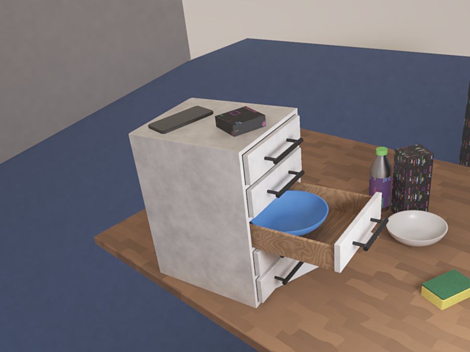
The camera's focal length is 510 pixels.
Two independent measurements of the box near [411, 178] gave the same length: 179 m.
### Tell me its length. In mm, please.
Roughly 179 mm. The 179 m figure must have the wrong number or unit.

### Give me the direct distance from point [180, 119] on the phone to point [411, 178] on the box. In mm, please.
649 mm.

